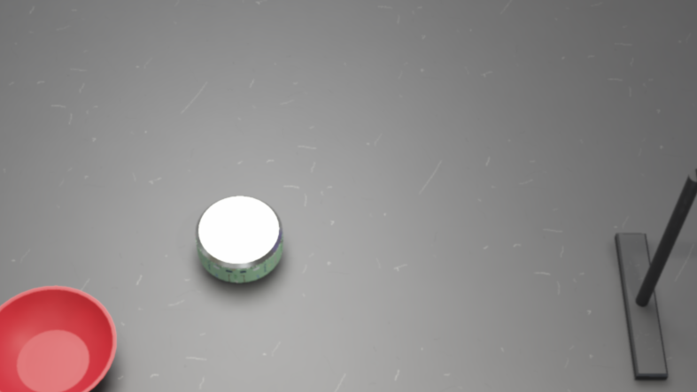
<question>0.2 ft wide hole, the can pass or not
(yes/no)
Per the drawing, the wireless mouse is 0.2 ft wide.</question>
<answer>no</answer>
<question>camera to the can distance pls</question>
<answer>4.1 ft</answer>
